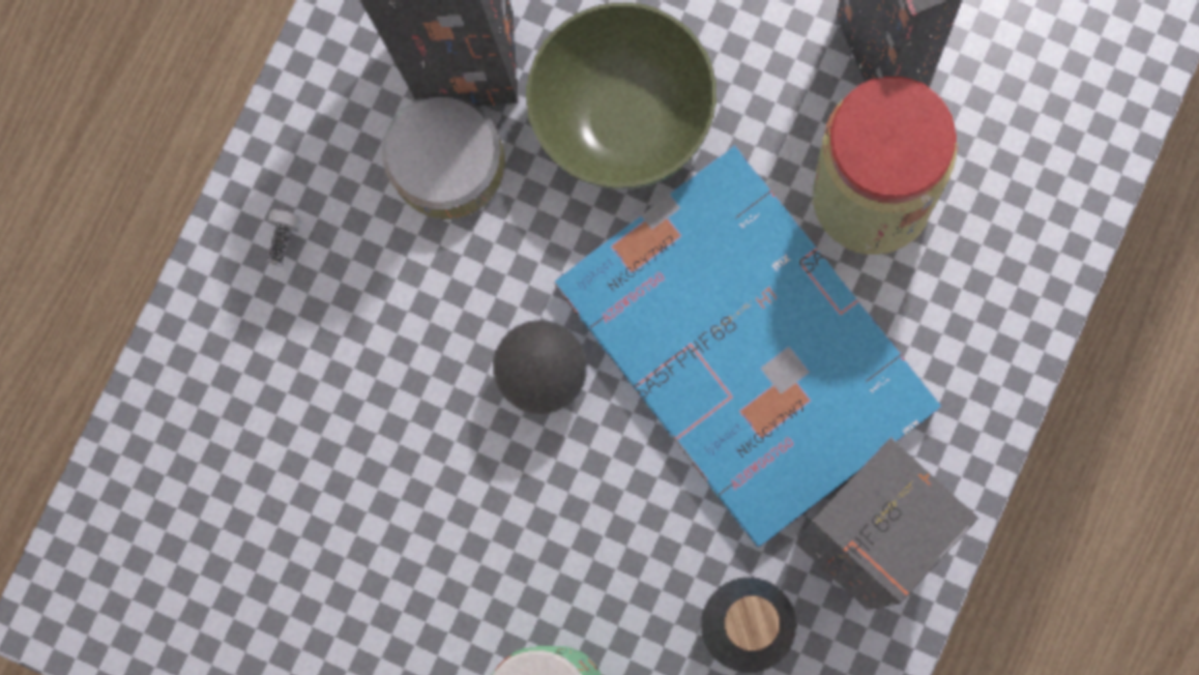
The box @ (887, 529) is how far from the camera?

~87.3 cm.

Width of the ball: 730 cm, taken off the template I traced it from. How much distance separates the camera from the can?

~106.2 cm.

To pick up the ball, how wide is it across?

It looks closer to 6.4 cm, so I'd double-check that 730 cm.

